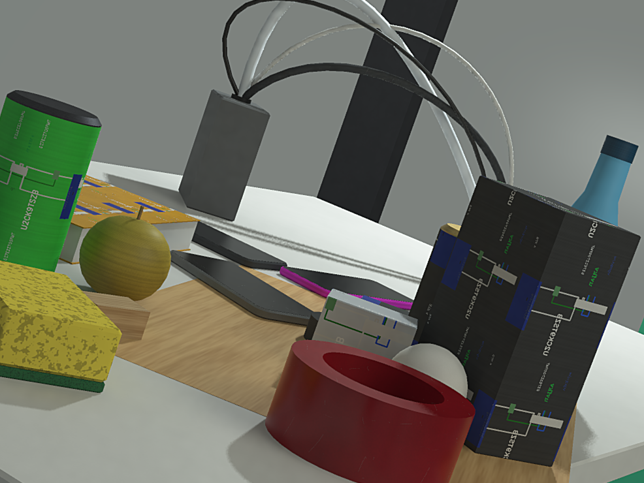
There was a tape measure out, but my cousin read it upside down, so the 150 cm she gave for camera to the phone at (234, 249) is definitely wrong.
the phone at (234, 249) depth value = 126.5 cm.
